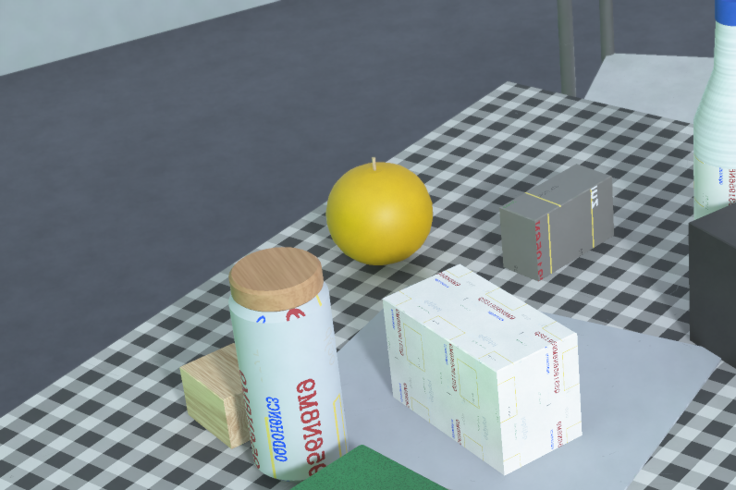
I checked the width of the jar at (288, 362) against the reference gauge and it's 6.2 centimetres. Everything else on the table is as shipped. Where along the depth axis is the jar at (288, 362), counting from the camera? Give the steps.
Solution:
True span = 6.2 cm, as given
Edges: (239, 372), (337, 356)
Span in the image = √((337 − 239)² + (372 − 356)²) = 99 px
Focal length ≈ 1860 px
Distance = focal length × true span / span in the image = 1860 × 6.2 / 99 = 116.5 cm
